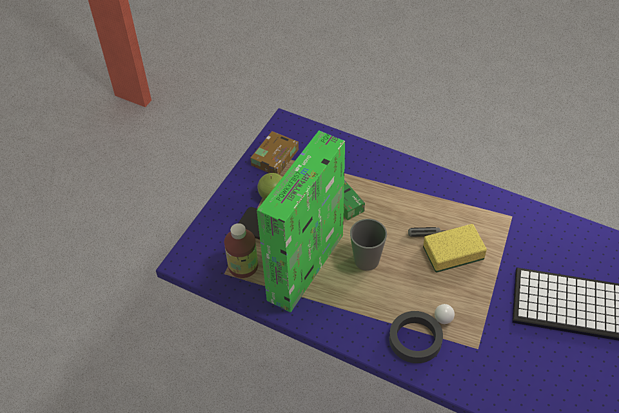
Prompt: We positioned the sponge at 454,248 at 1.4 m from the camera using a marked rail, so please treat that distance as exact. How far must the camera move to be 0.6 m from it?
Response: 0.8 m

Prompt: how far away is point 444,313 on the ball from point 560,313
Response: 0.19 m

